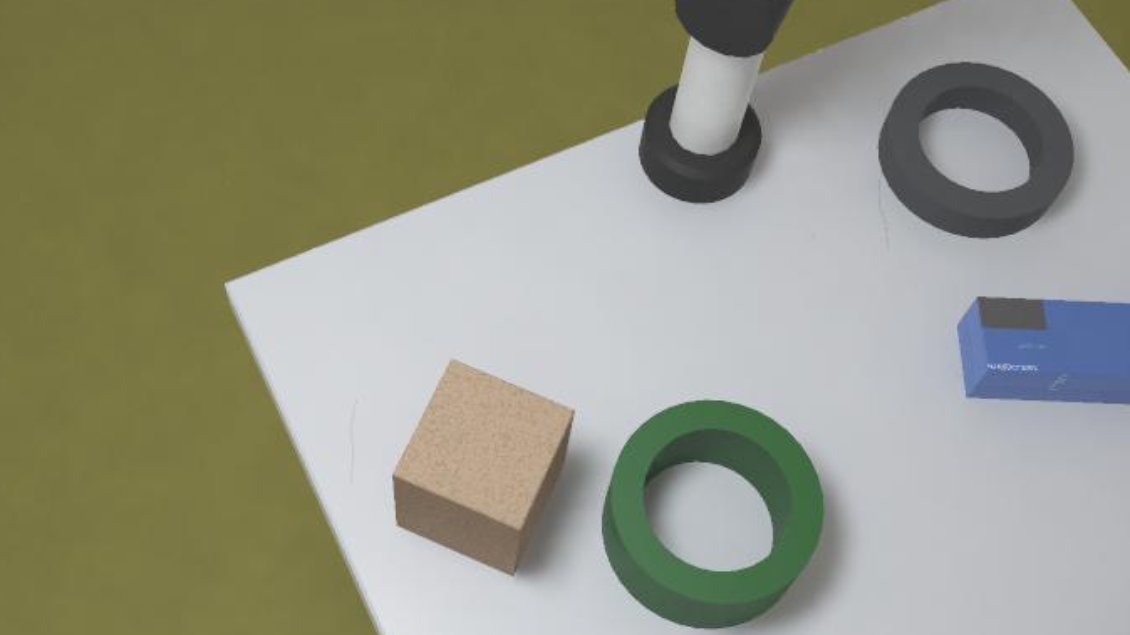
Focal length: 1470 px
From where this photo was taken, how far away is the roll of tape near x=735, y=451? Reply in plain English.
Depth: 78.4 centimeters.
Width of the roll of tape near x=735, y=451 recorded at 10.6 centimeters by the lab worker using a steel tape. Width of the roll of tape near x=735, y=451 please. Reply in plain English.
10.6 centimeters wide.
